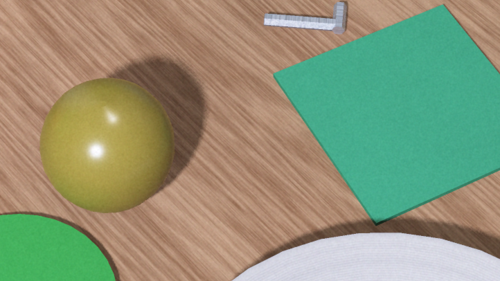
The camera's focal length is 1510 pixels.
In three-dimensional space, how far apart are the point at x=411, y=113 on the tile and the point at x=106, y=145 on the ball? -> Approx. 14.9 centimeters
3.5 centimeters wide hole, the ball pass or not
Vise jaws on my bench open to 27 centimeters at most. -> Nope
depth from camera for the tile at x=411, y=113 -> Approx. 67.8 centimeters
